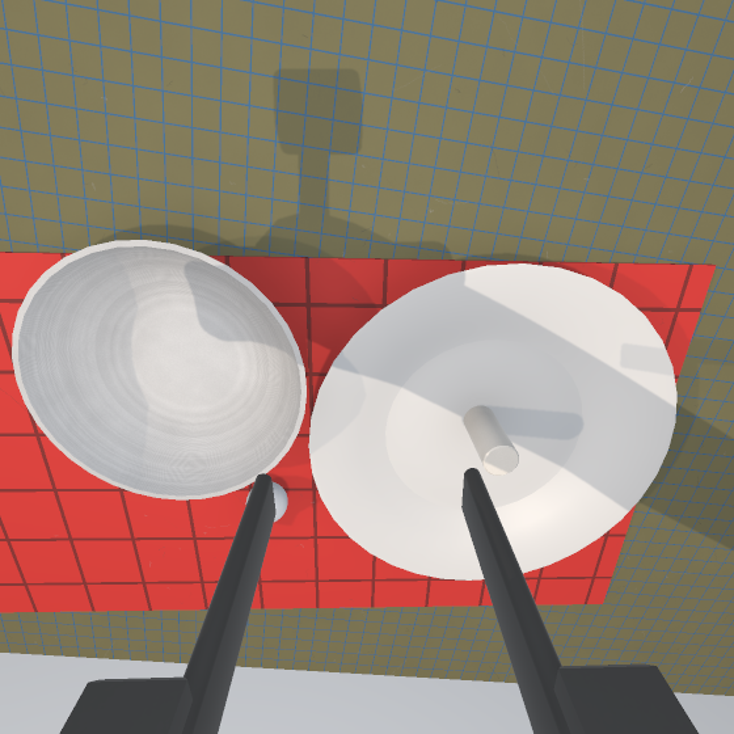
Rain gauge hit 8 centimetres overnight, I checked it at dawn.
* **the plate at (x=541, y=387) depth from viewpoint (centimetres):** 28
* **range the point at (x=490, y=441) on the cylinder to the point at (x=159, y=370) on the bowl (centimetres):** 20
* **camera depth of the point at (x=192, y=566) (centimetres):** 33
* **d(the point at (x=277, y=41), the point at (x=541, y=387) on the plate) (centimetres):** 24
